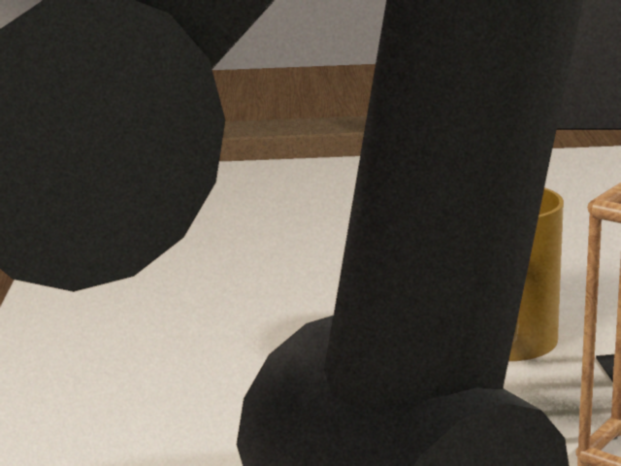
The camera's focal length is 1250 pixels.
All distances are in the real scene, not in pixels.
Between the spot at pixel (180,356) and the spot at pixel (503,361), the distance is 0.546 m.
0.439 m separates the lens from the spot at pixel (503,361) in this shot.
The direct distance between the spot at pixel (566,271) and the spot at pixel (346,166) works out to 0.362 m.
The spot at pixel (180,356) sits 0.957 m from the camera.
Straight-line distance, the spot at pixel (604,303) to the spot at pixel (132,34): 0.742 m.
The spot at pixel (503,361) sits 0.439 m from the camera.
